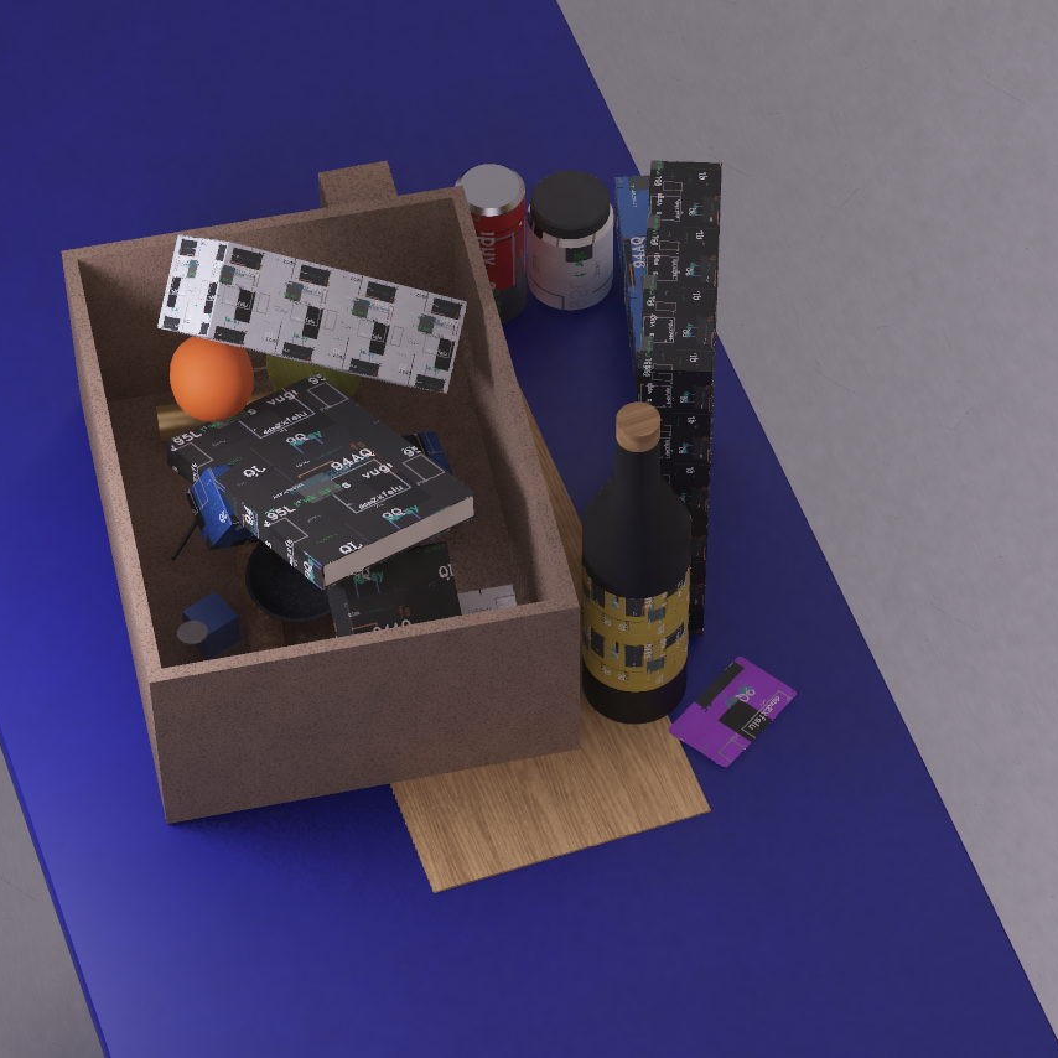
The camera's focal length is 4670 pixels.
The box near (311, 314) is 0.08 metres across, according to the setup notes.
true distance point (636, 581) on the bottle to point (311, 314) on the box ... 0.35 metres
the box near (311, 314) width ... 0.08 metres
